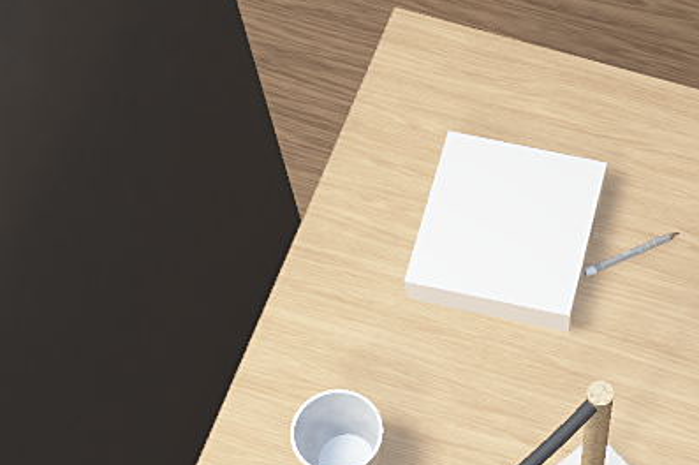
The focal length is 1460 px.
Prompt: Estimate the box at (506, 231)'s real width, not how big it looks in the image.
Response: Maybe 0.16 m.

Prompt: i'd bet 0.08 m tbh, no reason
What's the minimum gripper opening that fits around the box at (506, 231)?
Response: The box at (506, 231): about 0.16 m.

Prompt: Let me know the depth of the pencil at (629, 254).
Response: Its depth is about 1.45 m.

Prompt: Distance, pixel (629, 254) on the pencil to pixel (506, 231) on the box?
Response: It's about 0.13 m.

